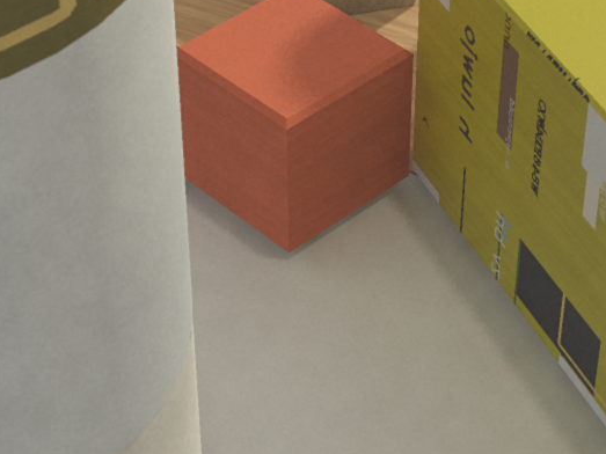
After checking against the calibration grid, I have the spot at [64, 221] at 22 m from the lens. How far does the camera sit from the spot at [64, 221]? Roughly 22 centimeters. The 22 m figure must have the wrong number or unit.
